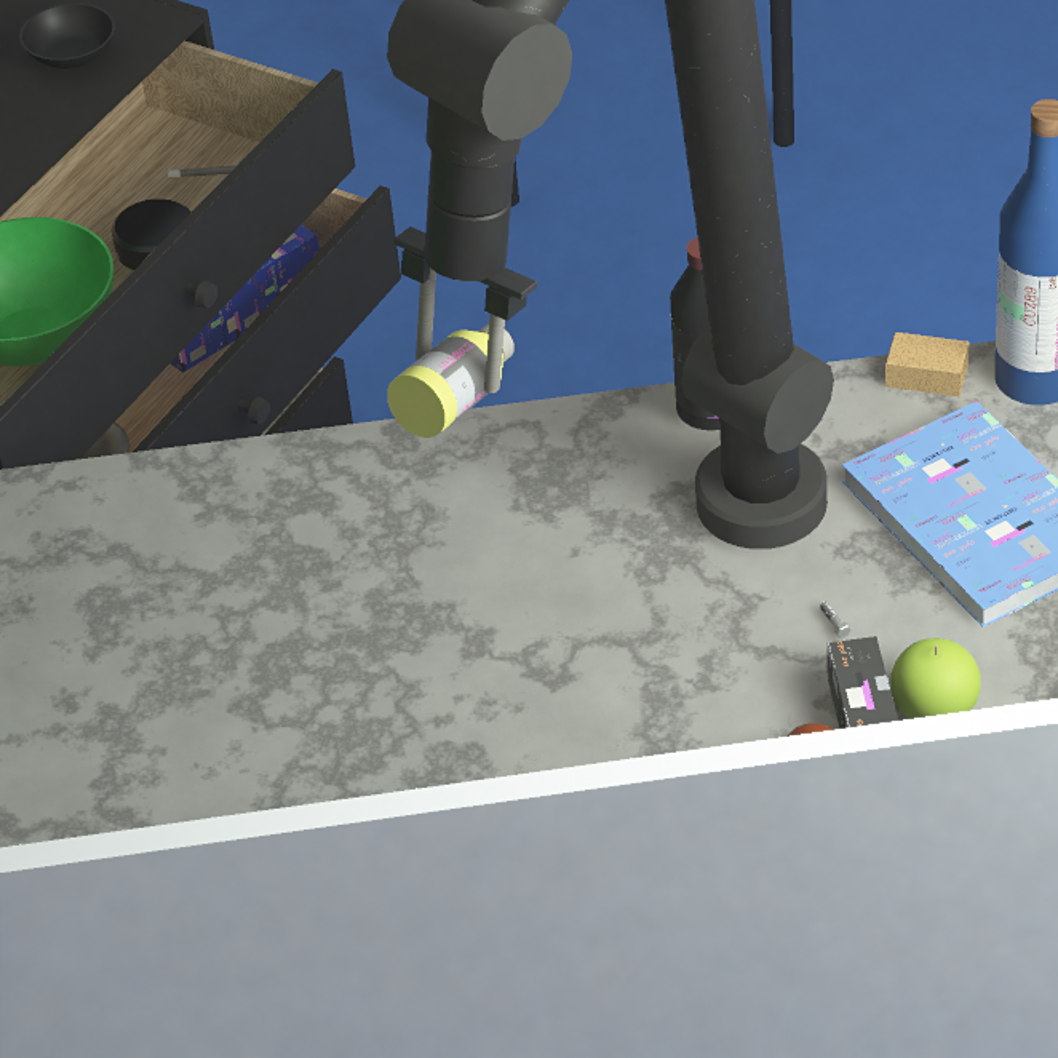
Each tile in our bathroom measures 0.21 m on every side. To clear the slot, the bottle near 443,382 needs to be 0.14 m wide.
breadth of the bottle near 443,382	0.05 m.
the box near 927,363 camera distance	2.96 m.
